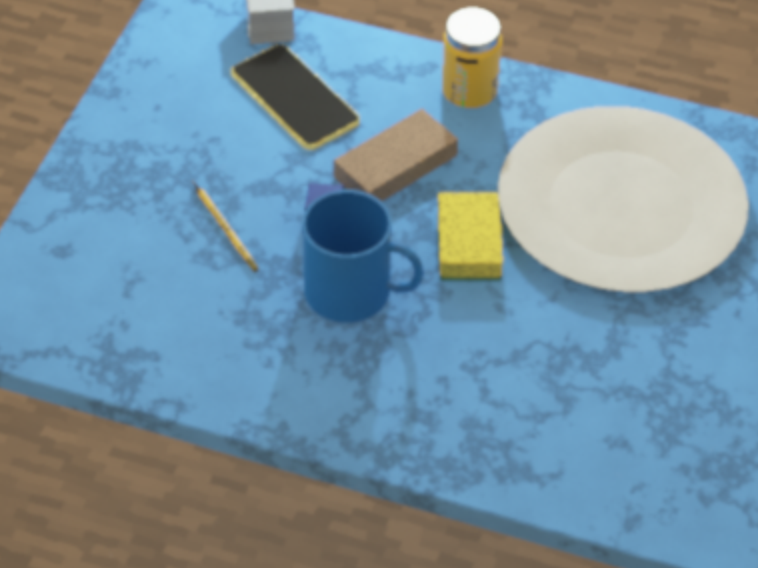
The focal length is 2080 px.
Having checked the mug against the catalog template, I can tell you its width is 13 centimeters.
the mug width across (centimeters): 13
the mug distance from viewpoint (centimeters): 255
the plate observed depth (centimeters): 276
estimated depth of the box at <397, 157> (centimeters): 277
